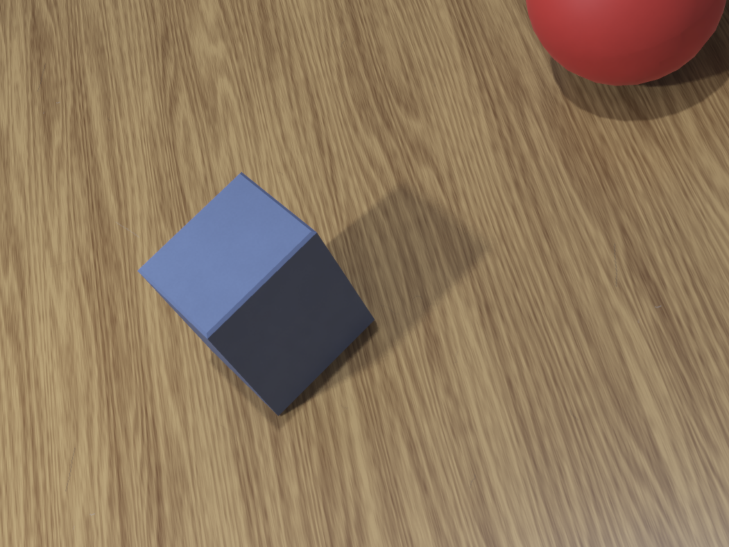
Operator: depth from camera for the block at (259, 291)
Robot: 452 millimeters
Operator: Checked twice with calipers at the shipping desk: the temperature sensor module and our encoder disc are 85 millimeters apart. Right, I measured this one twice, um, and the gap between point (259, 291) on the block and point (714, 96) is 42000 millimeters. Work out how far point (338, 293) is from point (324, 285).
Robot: 11 millimeters
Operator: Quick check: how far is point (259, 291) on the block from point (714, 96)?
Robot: It looks closer to 215 millimeters, so I'd double-check that 42000 millimeters.
